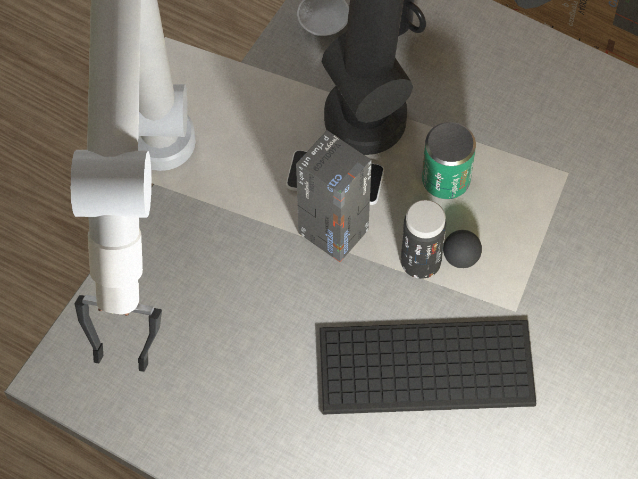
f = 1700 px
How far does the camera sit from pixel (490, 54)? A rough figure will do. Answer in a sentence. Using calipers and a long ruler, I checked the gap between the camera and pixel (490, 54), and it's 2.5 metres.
You said it's 2.5 metres.
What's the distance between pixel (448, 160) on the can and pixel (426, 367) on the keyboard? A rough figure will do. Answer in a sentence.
It comes to 0.3 metres.
